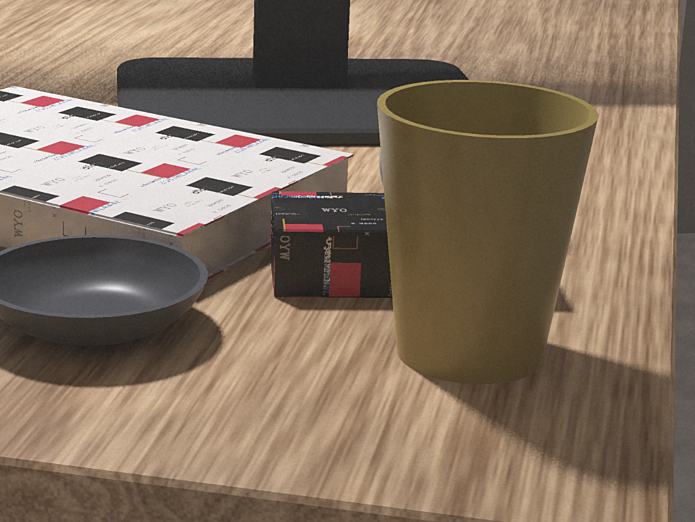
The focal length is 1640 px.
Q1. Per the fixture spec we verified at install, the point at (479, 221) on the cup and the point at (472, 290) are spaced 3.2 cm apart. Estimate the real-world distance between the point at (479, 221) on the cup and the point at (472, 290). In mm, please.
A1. 32 mm

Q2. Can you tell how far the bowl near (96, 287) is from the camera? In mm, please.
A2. 766 mm

